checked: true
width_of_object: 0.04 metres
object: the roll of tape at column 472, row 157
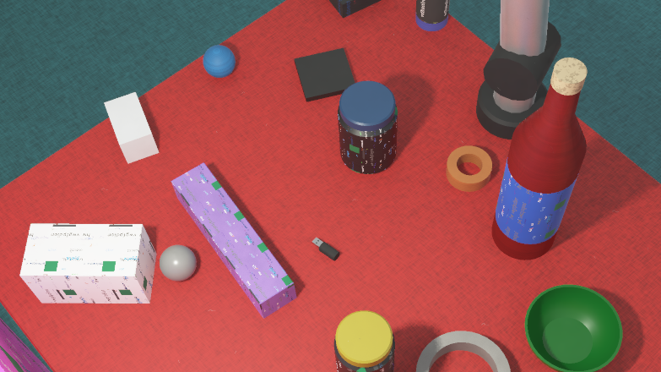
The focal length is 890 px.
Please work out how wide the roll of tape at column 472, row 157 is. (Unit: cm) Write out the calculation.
Real size ≈ 4.0 cm (as stated)
There's nothing to calculate: the width is 4.0 cm.
